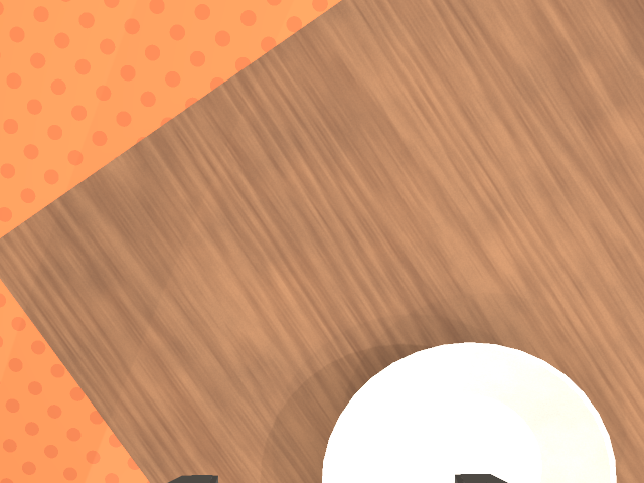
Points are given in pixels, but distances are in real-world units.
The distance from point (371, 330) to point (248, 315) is 6.7 cm.
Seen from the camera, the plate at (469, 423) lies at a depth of 39.4 cm.
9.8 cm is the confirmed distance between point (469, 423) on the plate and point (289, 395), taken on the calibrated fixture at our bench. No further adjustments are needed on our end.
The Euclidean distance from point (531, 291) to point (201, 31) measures 21.7 cm.
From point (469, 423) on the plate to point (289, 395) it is 9.8 cm.
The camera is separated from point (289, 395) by 39.9 cm.
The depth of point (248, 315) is 39.3 cm.
